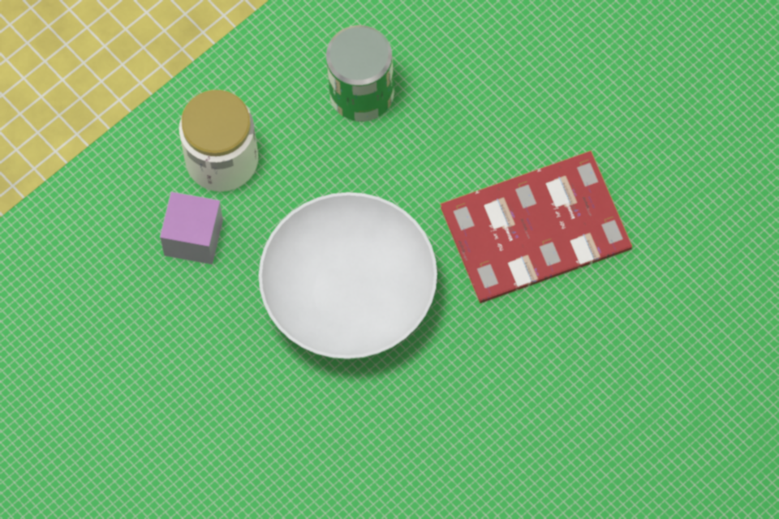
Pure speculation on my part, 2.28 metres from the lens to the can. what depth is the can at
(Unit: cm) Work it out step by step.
True size ≈ 7.2 cm
Opposite edges: (328, 74), (392, 71)
Apparent size = sqrt((392 - 328)^2 + (74 - 71)^2) = 64 px
Focal length ≈ 3510 px
Distance = focal length * true size / apparent size = 3510 * 7.2 / 64 = 394.9 cm
